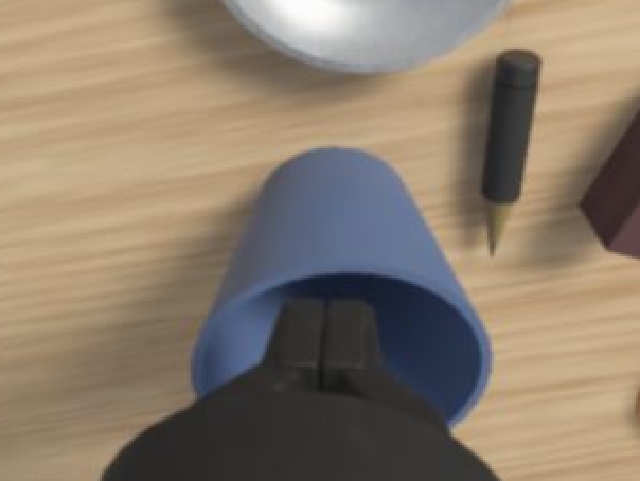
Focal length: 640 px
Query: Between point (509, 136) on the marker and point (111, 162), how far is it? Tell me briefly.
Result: Close to 142 millimeters.
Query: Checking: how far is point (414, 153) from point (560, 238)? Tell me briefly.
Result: Around 76 millimeters, point to point.
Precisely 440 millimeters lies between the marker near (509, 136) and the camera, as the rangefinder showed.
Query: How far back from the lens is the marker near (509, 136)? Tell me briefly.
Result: It's 440 millimeters, as stated.
